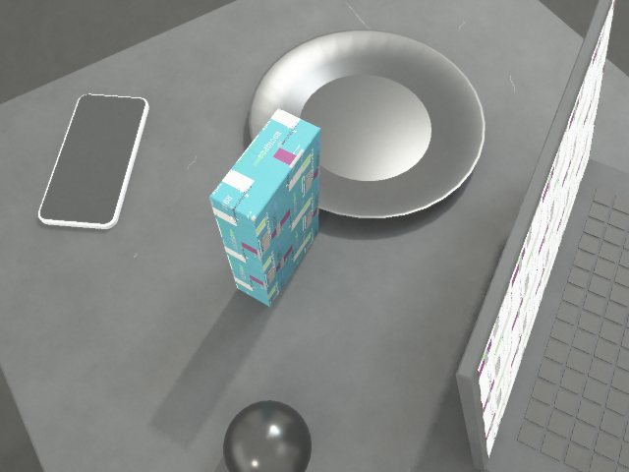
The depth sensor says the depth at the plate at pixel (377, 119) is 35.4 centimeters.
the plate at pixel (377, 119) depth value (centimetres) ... 35.4
